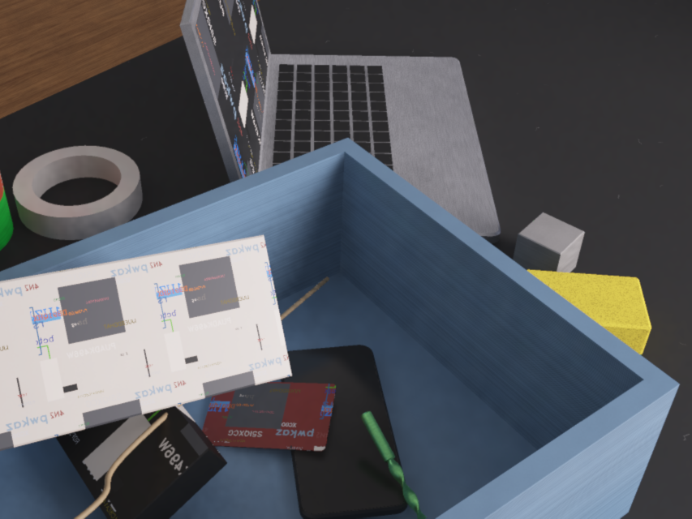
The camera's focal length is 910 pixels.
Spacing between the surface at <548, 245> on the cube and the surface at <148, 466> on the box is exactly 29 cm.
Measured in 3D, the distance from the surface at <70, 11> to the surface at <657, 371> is 206 cm.
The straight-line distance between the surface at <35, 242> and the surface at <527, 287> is 34 cm.
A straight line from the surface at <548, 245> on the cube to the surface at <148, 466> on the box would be 29 cm long.
